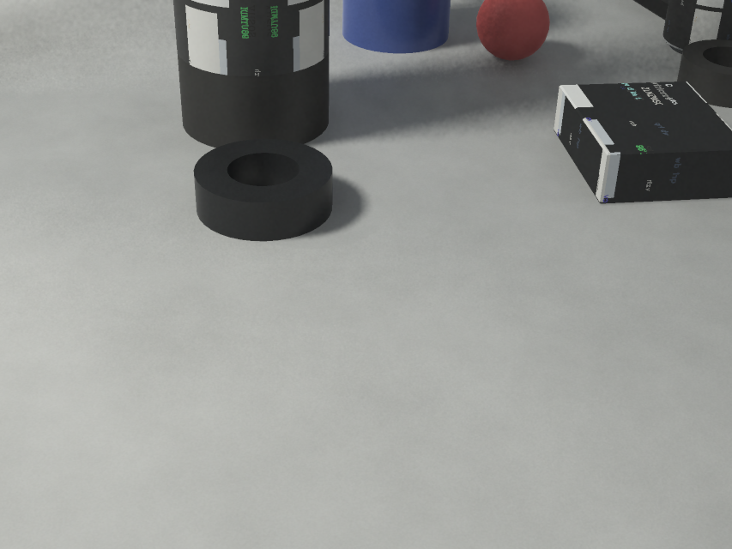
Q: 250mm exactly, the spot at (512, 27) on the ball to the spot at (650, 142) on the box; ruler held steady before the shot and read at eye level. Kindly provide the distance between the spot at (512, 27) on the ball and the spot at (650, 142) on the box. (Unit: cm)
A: 25 cm.
